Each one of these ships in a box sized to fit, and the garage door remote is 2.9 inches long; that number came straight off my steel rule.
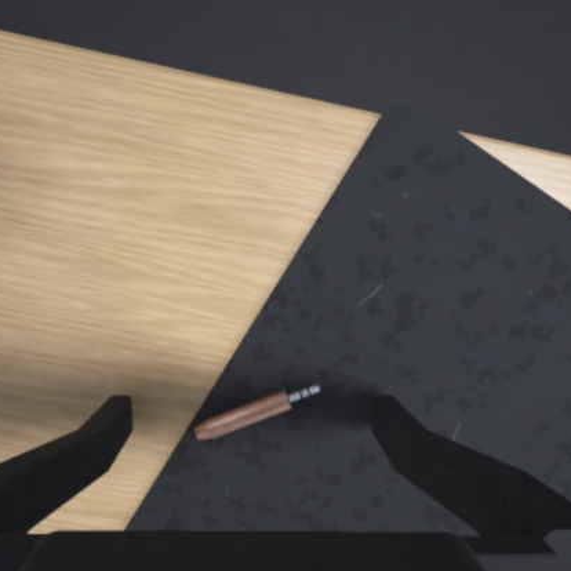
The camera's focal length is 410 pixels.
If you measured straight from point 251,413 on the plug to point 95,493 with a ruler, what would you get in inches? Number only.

3.3

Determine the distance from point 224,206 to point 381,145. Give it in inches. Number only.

2.5

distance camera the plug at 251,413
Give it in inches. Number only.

6.5

